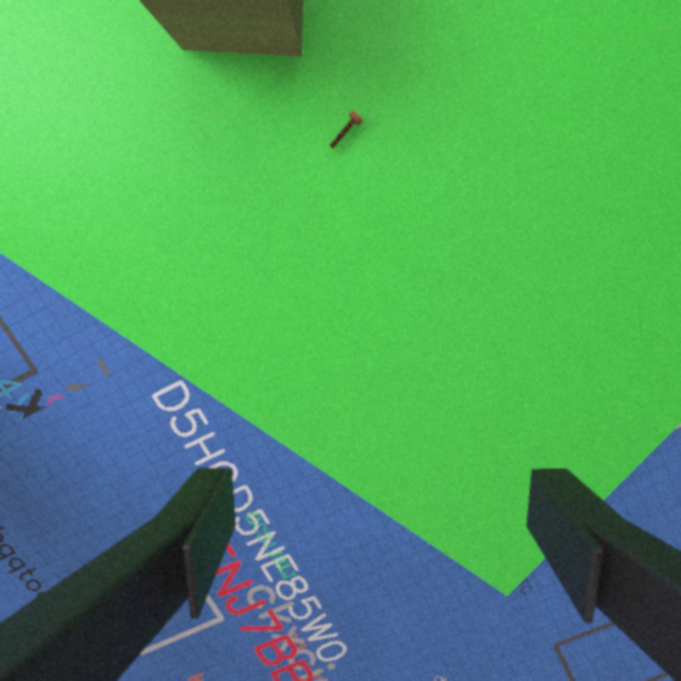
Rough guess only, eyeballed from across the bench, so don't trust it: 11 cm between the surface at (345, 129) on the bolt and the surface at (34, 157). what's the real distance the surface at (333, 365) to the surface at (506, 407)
9.8 cm
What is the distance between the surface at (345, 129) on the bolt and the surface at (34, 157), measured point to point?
15.3 cm
